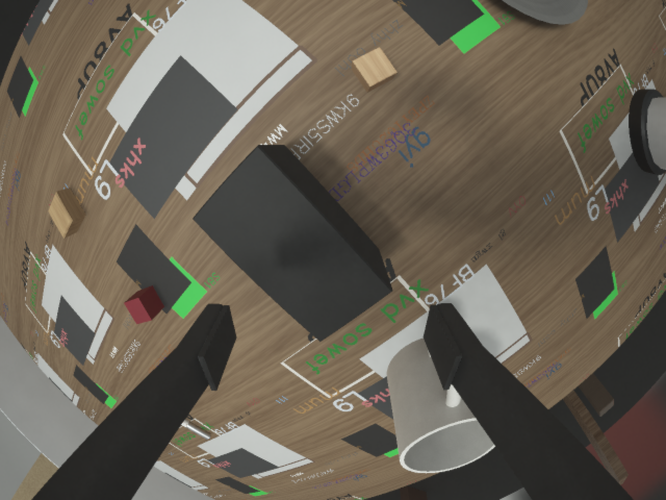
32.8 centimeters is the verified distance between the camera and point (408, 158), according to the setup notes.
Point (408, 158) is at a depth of 32.8 centimeters.
